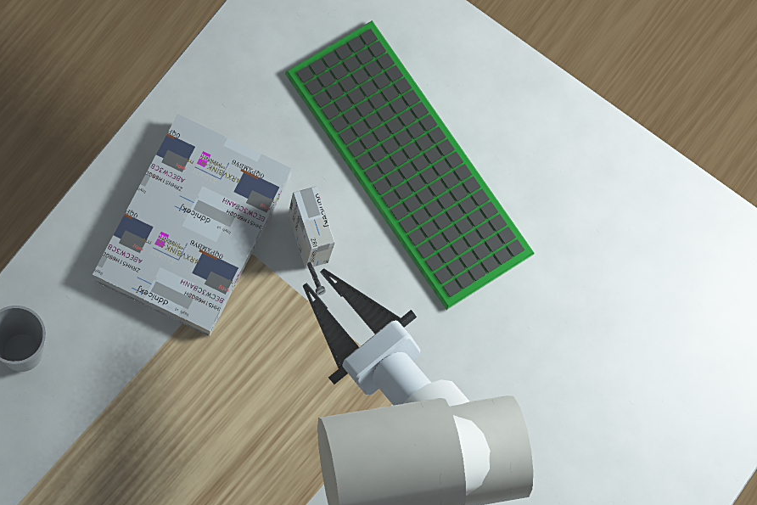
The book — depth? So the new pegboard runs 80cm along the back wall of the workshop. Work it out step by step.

Physical size ≈ 23.0 cm
Opposite edges: (149, 307), (234, 141)
Size in pixels = √((234 - 149)² + (307 - 141)²) = 186 px
Focal length ≈ 1690 px
Distance = focal length × physical size / size in pixels = 1690 × 23.0 / 186 = 209.0 cm
